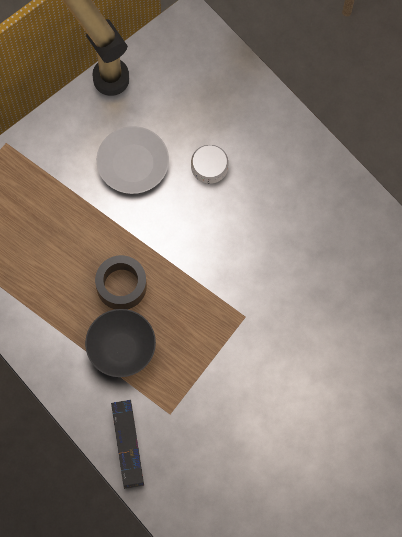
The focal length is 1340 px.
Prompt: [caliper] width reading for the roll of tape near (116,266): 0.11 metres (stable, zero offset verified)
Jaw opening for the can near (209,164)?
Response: 0.08 metres wide.

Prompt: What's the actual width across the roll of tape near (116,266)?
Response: 0.11 metres

